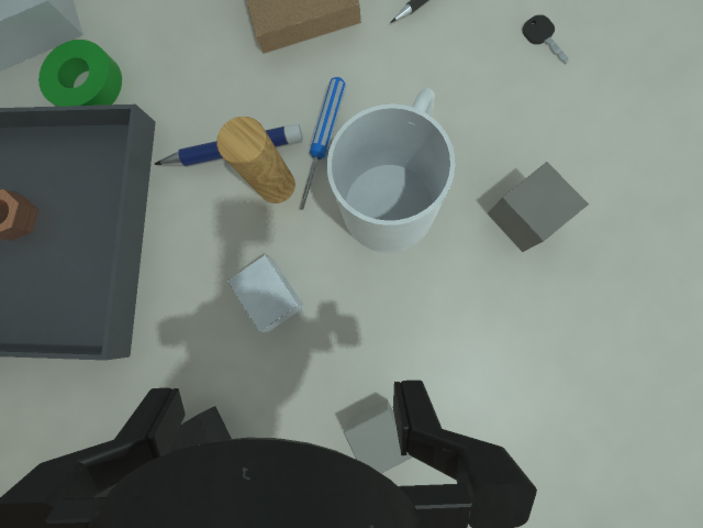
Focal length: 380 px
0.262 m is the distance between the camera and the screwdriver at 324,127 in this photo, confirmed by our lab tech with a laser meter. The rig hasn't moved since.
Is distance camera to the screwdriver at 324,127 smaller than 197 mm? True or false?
False
